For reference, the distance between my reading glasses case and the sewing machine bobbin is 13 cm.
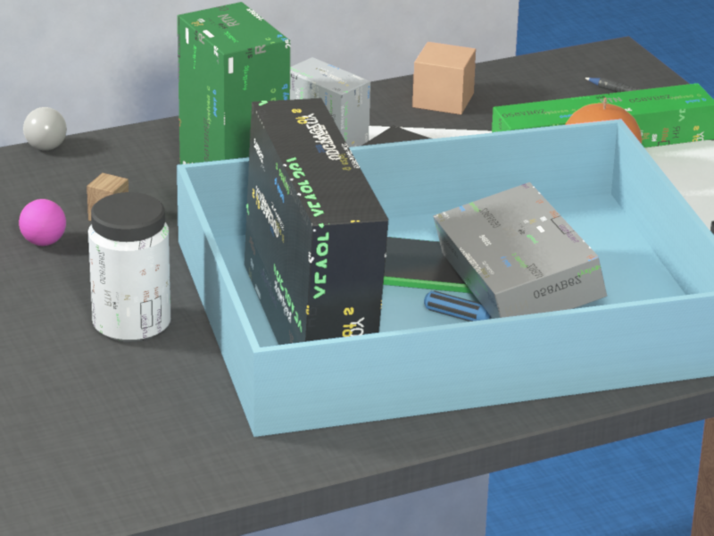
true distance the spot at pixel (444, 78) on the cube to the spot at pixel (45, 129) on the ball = 38 cm
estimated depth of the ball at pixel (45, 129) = 205 cm
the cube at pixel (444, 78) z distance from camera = 215 cm
